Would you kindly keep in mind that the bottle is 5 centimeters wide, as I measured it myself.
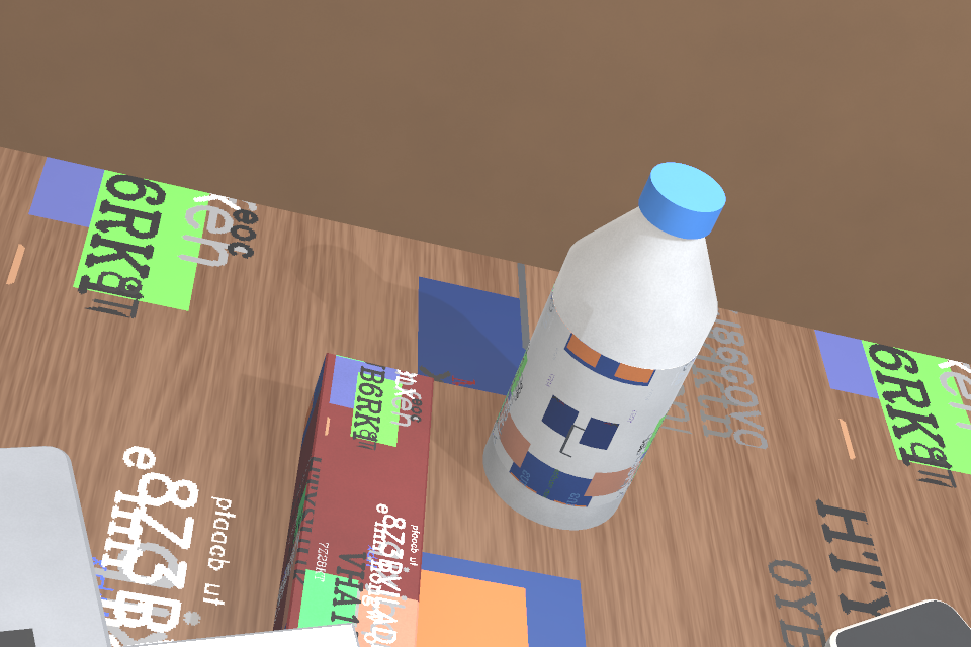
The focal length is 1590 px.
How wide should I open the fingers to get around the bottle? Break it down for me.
Actual size = 5.0 cm (as stated)
No estimate is needed, so the answer is 5.0 cm.
